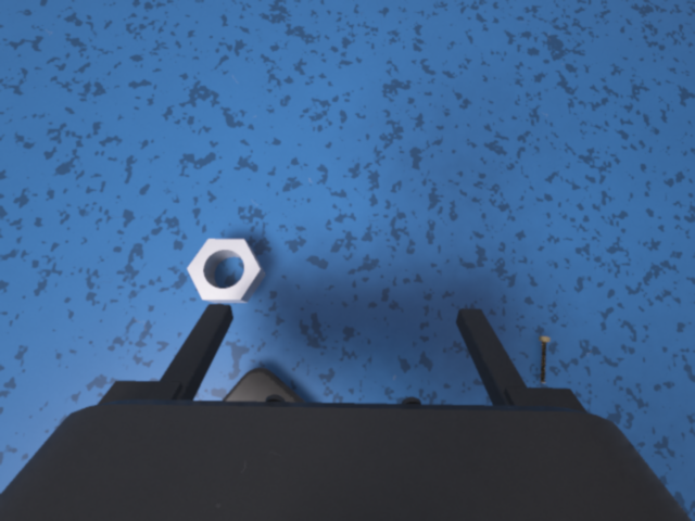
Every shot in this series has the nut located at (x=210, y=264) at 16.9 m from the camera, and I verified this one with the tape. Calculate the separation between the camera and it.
Roughly 16.9 cm. The 16.9 m figure must have the wrong number or unit.
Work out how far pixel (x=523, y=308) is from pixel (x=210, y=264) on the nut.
18.4 cm
